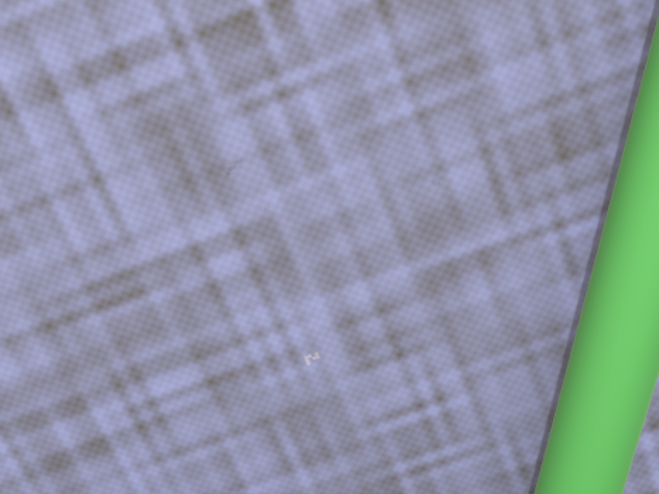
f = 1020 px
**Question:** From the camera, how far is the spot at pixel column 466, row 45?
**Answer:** about 96 millimetres

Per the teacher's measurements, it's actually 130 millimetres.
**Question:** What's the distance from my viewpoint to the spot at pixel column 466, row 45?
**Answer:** 130 millimetres

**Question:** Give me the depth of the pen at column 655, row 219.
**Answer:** about 130 millimetres

